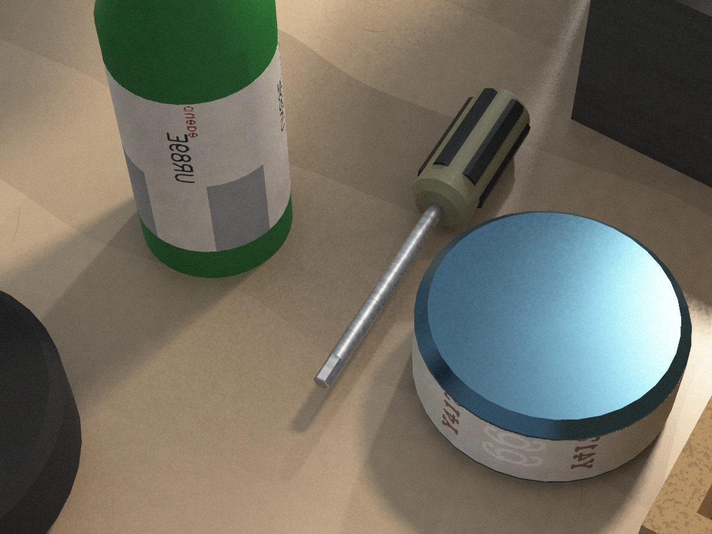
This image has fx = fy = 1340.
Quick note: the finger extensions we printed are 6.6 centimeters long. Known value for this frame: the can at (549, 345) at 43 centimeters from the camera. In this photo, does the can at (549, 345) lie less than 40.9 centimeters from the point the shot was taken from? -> no
